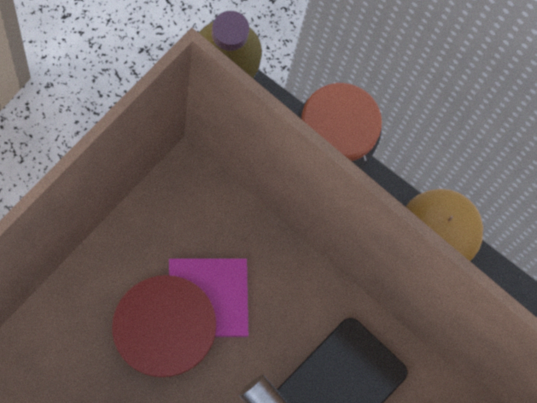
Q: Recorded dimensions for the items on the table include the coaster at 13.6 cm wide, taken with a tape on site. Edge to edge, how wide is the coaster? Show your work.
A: Actual span ≈ 13.6 cm, as given
No estimate is needed, so the answer is 13.6 cm.
